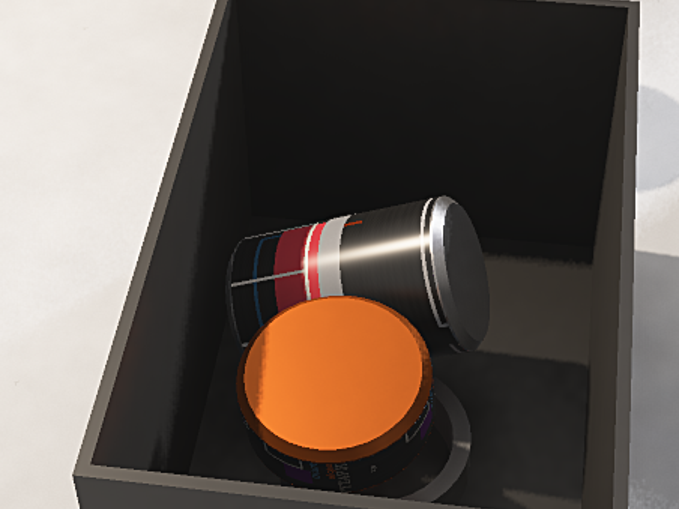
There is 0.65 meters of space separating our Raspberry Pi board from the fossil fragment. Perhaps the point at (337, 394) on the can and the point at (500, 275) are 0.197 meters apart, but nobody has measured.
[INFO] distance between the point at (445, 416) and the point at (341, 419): 0.118 meters
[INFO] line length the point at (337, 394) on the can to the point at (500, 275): 0.21 meters
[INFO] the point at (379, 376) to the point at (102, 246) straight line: 0.257 meters
